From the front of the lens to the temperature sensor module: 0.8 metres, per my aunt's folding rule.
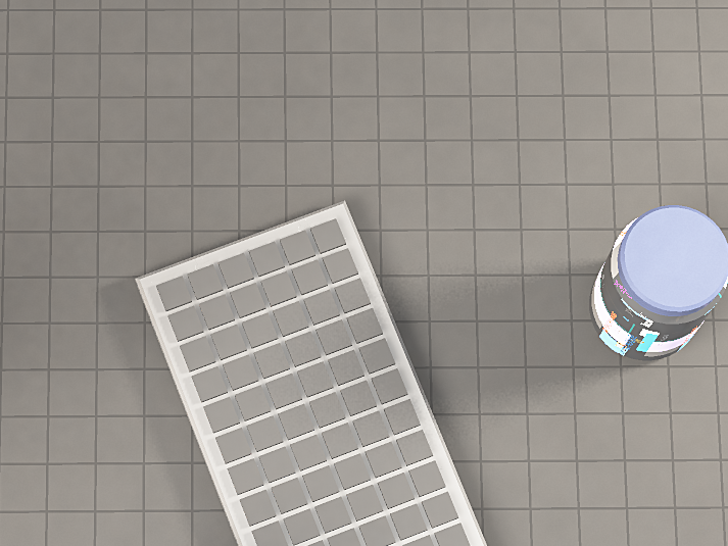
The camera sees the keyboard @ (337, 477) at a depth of 1.4 metres.
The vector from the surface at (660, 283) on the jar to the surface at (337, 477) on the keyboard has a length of 0.2 metres.
